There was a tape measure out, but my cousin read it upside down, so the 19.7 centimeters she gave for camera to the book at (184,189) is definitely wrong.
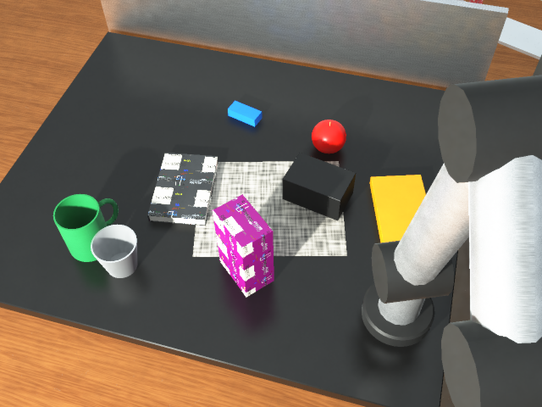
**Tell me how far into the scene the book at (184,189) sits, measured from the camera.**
Approx. 129.6 centimeters.

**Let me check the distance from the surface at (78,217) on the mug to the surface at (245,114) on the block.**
Approx. 45.6 centimeters.

